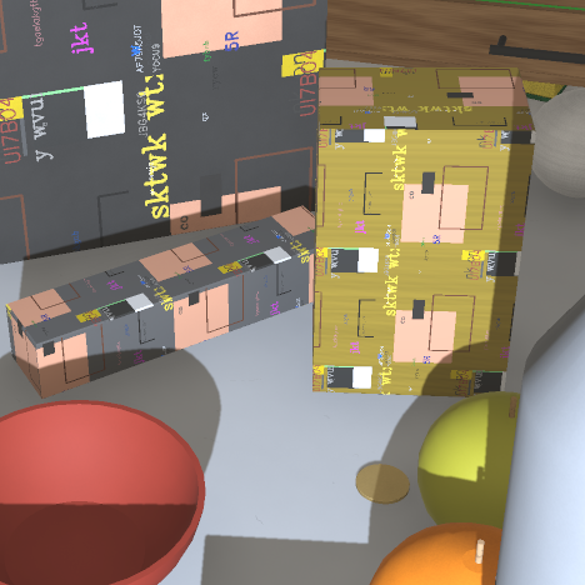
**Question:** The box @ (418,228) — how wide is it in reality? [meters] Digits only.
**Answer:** 0.096

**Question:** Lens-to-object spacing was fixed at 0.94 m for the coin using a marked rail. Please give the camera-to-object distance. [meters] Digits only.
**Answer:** 0.94

